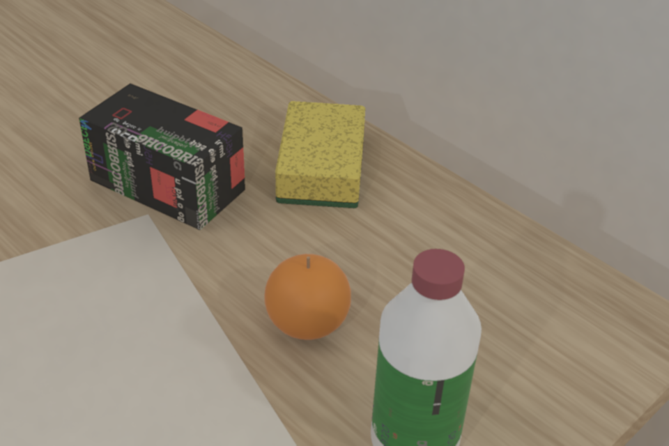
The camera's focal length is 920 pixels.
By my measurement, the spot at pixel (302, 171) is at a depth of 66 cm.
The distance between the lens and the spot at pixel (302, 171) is 66 cm.
